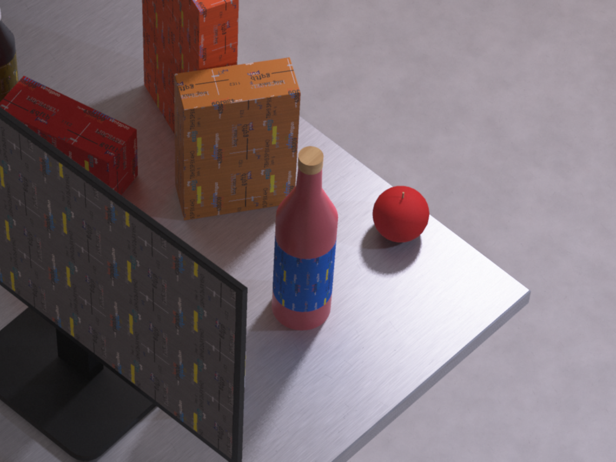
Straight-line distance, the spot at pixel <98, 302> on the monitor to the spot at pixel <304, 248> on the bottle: 0.27m.
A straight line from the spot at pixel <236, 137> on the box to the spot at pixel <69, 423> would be 0.42m long.
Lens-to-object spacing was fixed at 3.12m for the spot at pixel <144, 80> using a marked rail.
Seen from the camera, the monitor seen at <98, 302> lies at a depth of 2.64m.
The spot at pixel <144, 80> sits 3.12m from the camera.
